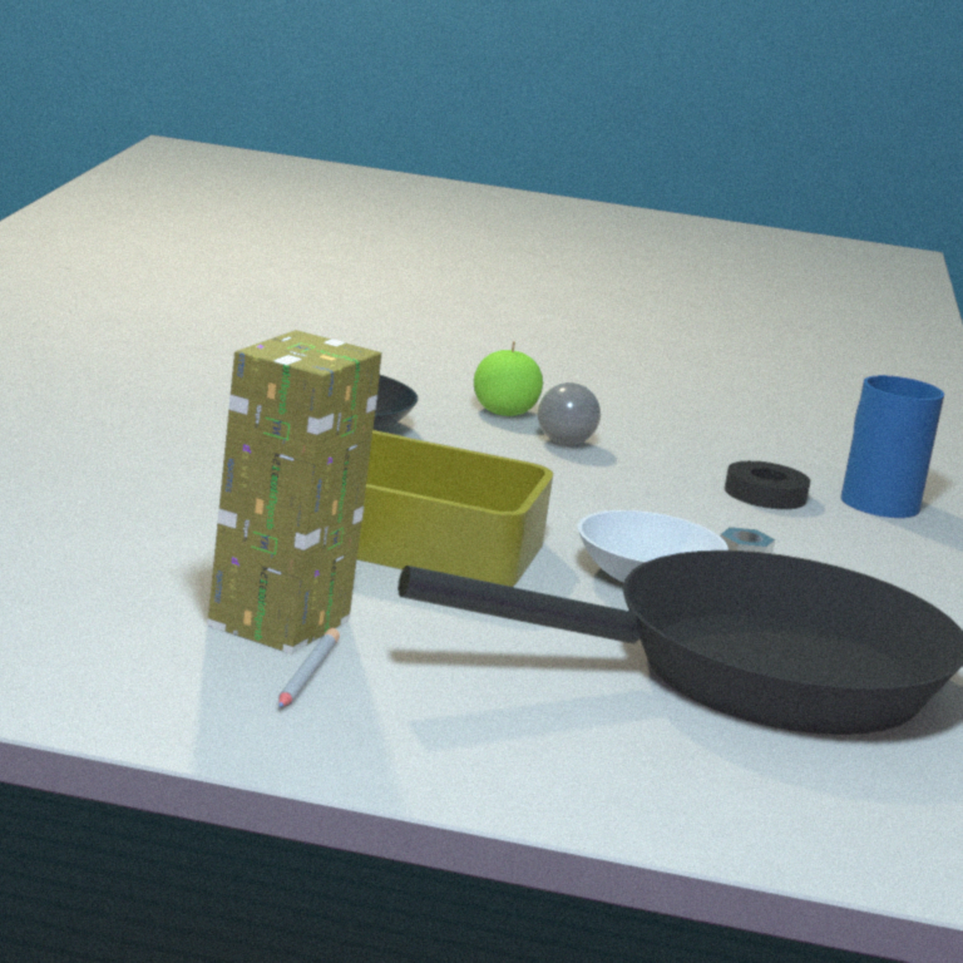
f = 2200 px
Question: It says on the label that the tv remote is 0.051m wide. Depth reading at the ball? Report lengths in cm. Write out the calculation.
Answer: Real size ≈ 5.5 cm
Endpoints: (538, 413), (599, 413)
Size in the image = 599 - 538 = 61 px
Distance from the camera = focal length * real size / size in the image = 2200 * 5.5 / 61 = 198.4 cm
